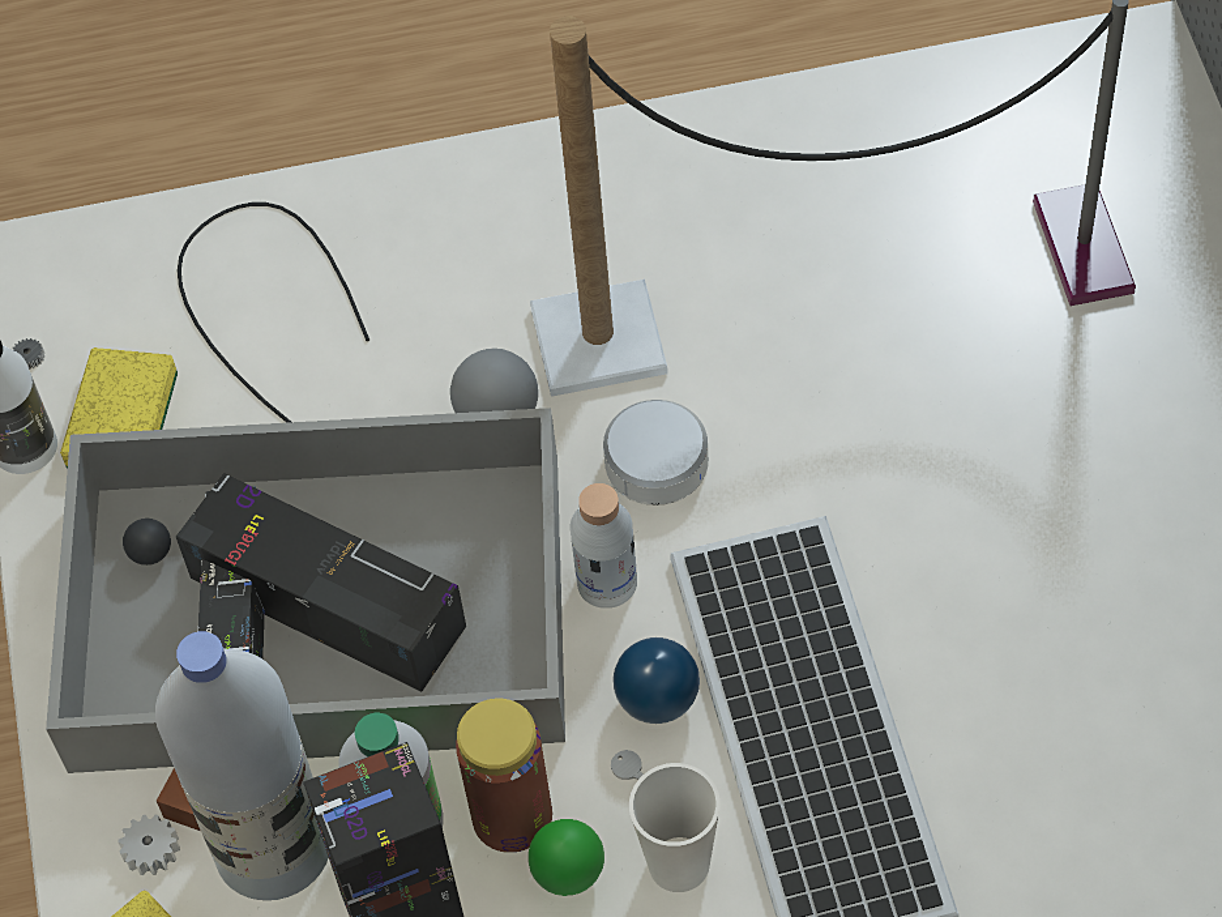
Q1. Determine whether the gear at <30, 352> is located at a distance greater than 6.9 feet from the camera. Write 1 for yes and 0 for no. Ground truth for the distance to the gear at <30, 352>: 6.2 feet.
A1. 0

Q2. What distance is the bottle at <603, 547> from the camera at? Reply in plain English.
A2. The z-distance from the camera to the bottle at <603, 547> is 5.7 feet.

